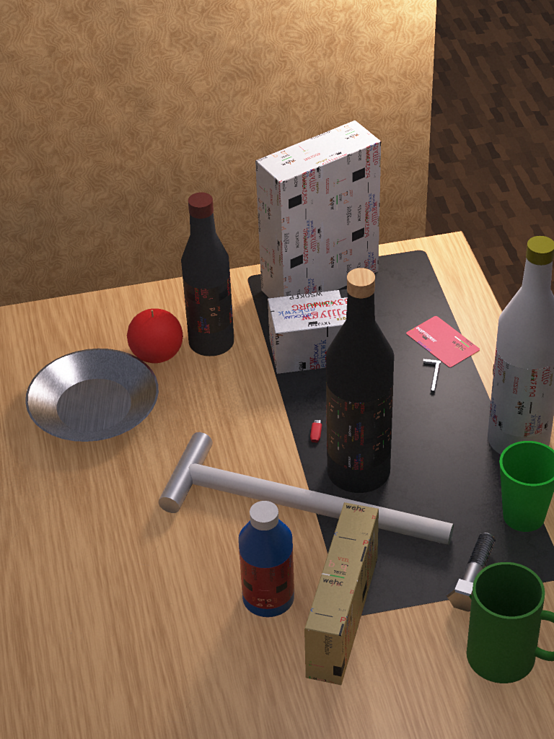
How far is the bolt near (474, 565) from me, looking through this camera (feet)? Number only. 5.5
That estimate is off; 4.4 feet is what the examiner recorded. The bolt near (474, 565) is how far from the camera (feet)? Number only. 4.4
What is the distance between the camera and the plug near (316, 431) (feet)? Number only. 4.9
